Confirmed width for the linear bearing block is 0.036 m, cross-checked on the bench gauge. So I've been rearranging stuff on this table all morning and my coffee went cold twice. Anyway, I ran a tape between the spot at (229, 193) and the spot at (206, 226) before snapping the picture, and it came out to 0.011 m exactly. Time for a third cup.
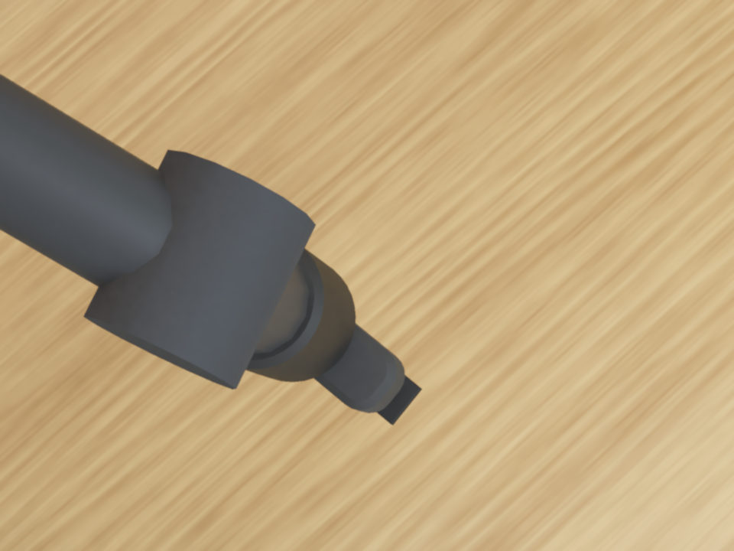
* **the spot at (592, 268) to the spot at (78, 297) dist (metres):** 0.257
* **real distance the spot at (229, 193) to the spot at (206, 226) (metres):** 0.011
